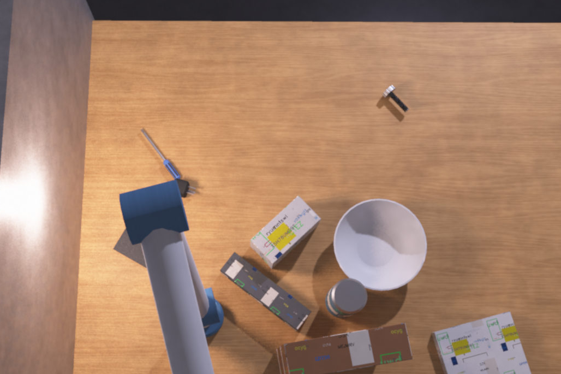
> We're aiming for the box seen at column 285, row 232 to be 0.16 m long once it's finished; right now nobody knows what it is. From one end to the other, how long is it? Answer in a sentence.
The true length of the box seen at column 285, row 232, not its pixel size, is 0.14 m.
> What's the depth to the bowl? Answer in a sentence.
The bowl has a depth from the camera of 1.48 m.
